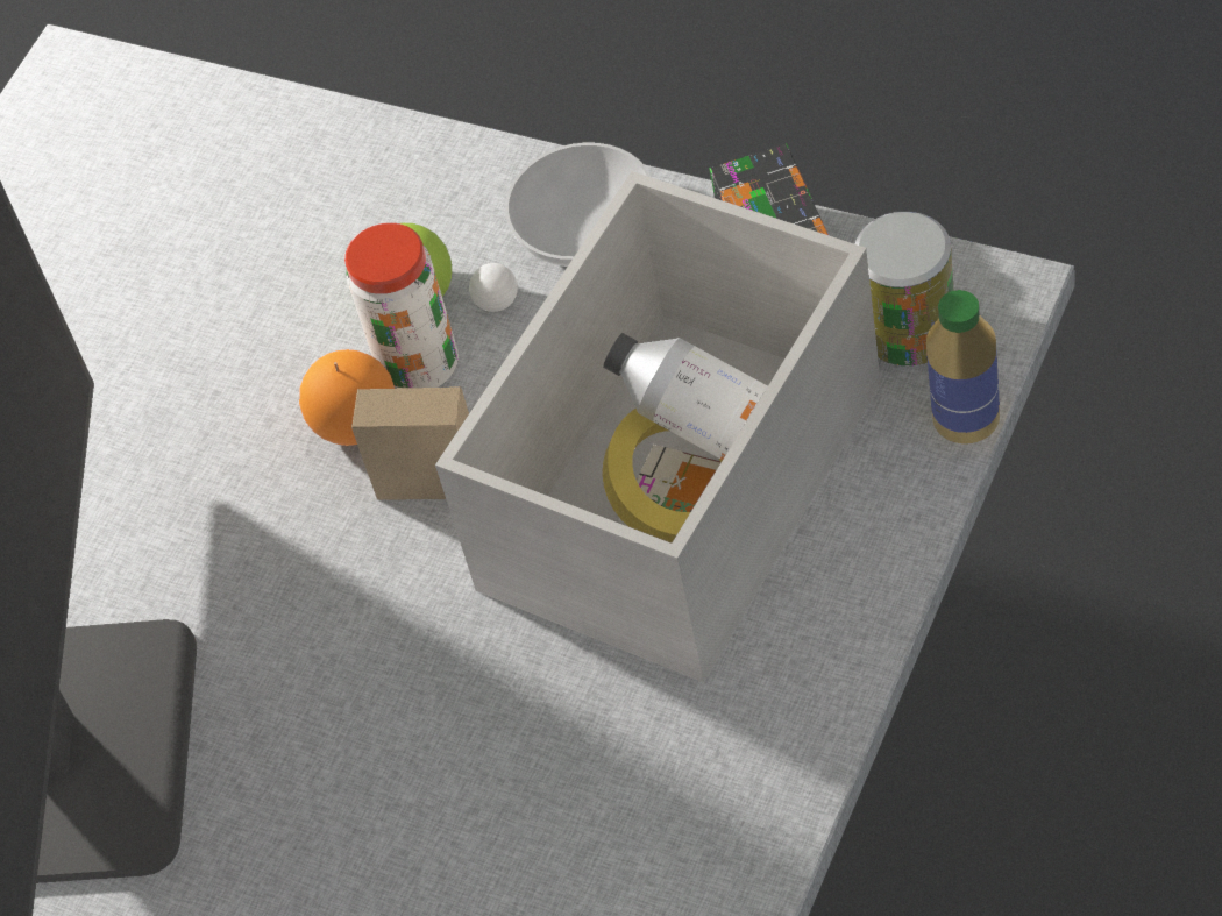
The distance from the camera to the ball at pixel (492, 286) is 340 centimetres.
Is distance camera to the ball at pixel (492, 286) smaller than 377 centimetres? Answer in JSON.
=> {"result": true}
